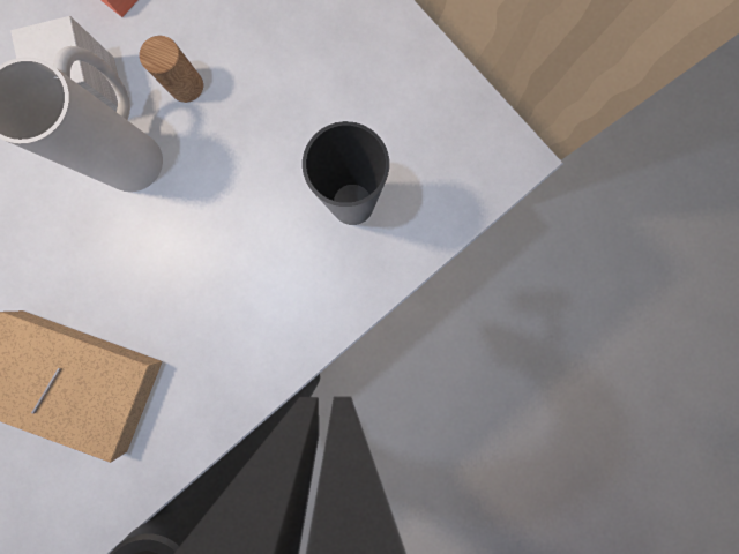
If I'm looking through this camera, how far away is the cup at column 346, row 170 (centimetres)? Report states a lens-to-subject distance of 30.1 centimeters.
30.1 centimeters.
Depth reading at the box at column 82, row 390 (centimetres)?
About 29.9 centimeters.
